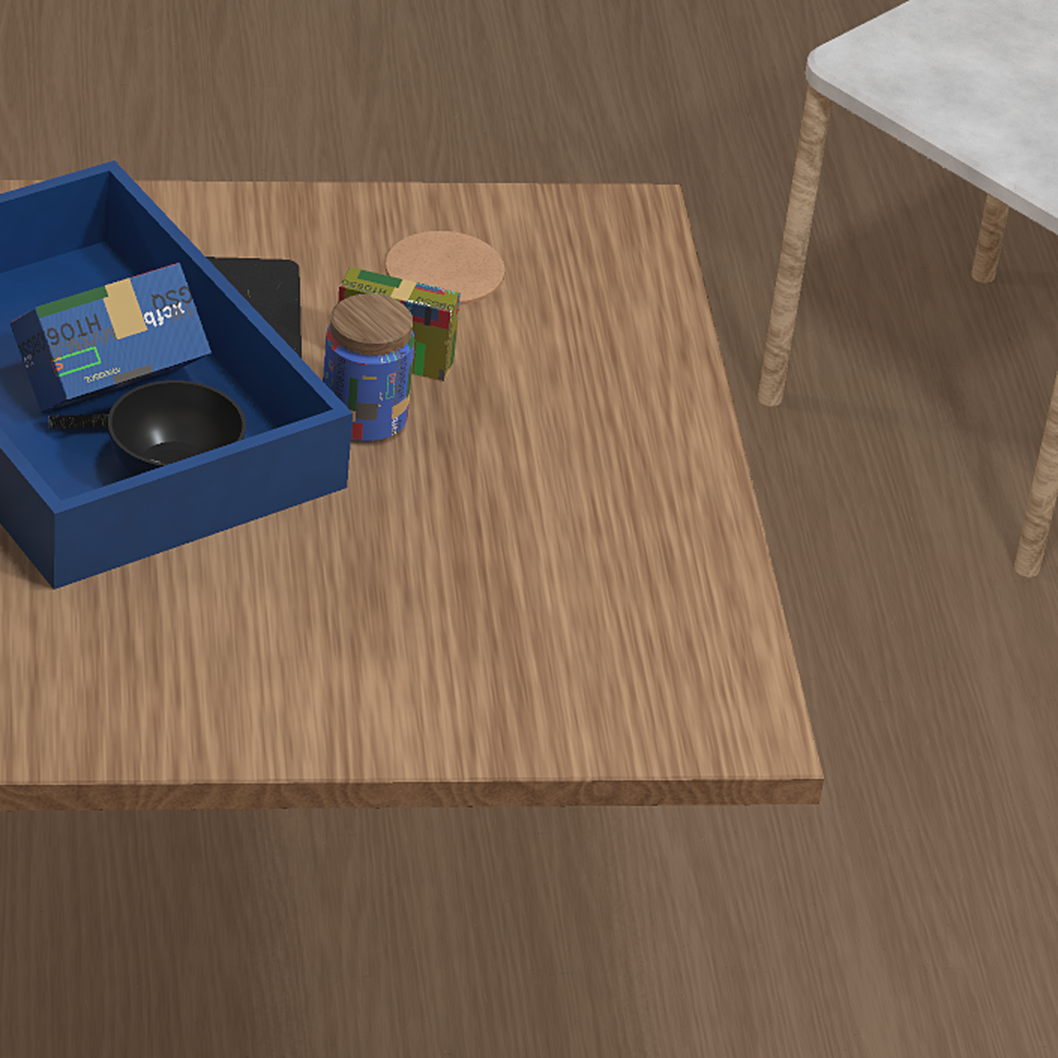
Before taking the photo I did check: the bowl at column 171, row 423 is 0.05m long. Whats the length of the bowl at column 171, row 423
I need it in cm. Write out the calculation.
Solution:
True span ≈ 5.0 cm (as stated)
There's nothing to calculate: the length is 5.0 cm.
